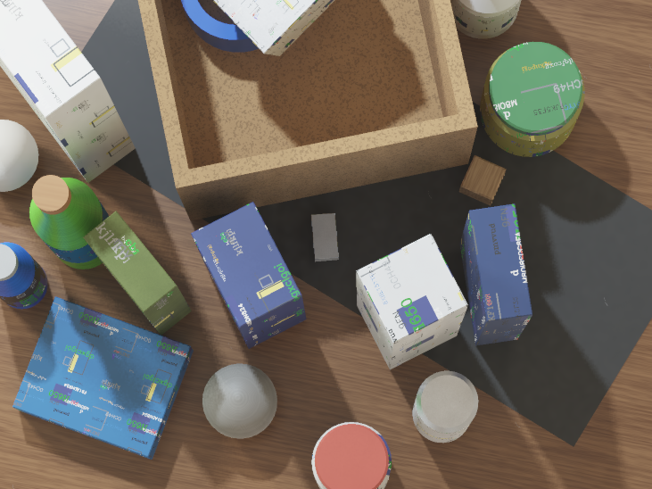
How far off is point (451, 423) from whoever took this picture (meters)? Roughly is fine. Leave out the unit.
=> 2
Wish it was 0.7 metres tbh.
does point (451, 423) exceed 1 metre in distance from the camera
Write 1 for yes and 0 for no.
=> 1
